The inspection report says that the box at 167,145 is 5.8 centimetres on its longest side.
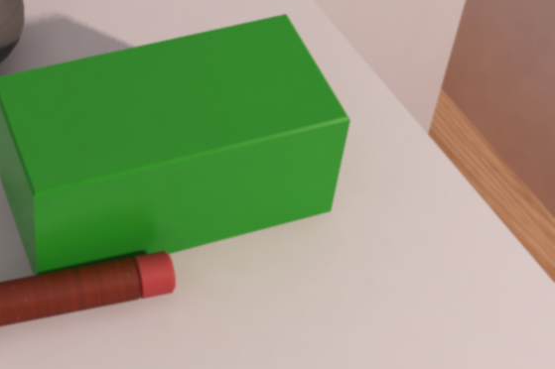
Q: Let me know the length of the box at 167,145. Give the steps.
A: Actual size = 5.8 cm (as stated)
So the length is 5.8 cm.
